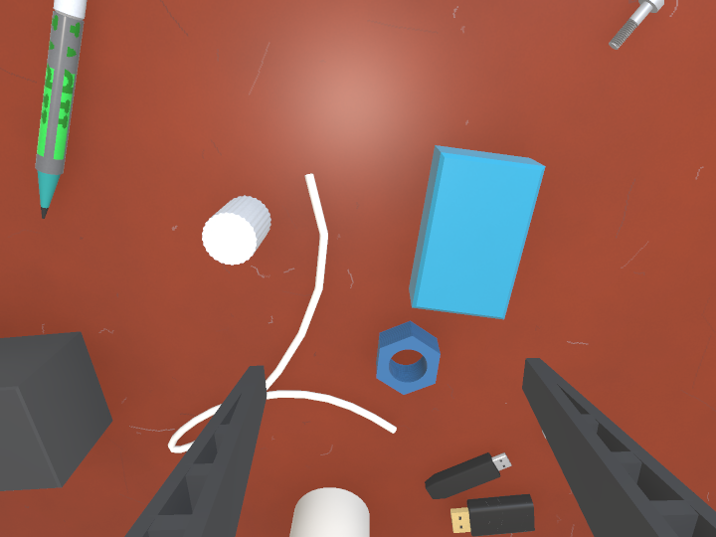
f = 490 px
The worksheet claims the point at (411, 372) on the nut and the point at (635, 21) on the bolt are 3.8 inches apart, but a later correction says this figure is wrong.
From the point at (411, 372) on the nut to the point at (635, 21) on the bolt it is 6.1 inches.
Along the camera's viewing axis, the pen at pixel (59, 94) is 6.9 inches out.
